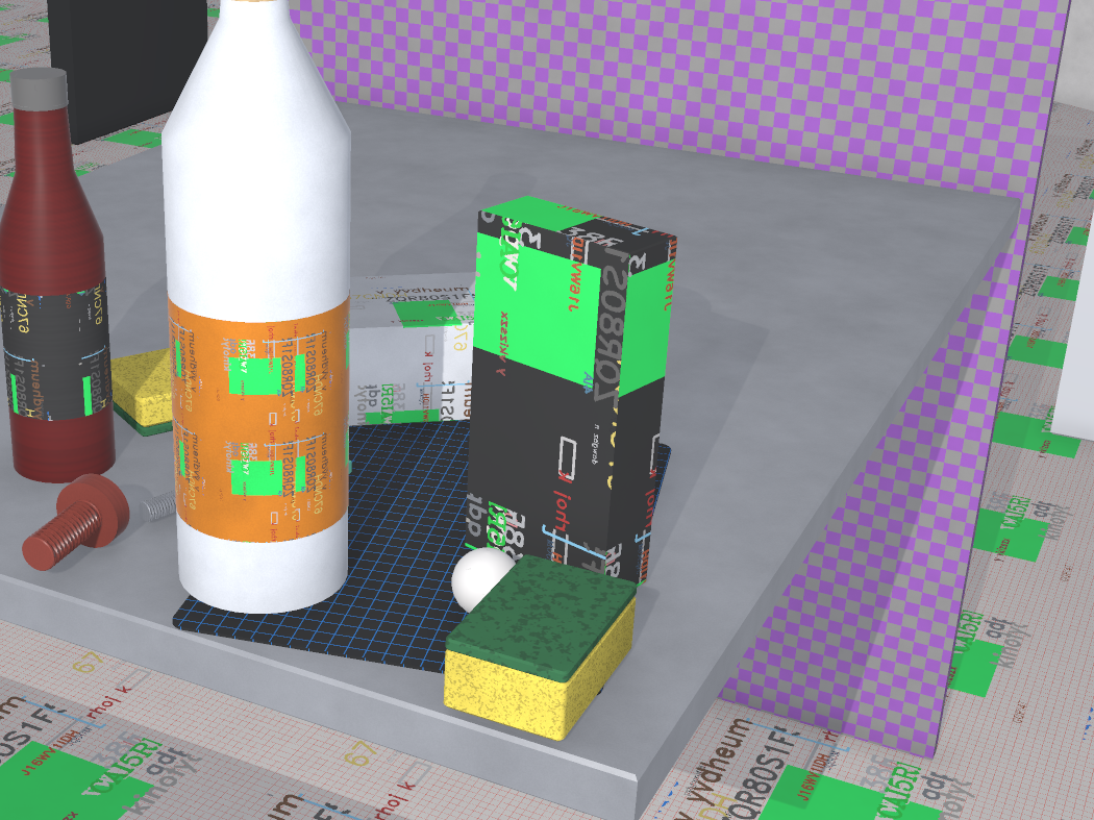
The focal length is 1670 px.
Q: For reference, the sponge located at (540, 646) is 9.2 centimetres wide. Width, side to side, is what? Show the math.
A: Actual span ≈ 9.2 cm (your figure)
There's nothing to calculate: the width is 9.2 cm.
